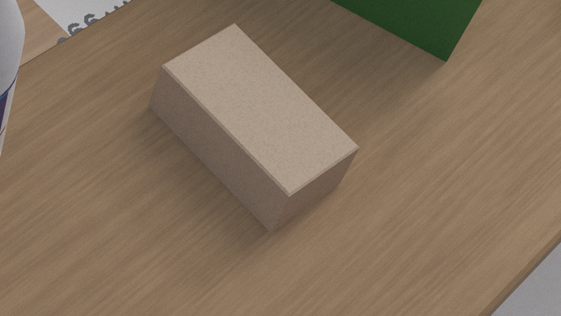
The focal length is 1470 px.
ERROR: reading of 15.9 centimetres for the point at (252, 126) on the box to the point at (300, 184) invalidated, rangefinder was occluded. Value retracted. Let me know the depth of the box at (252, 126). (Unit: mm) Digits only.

532

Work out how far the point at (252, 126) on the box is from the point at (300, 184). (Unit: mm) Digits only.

28

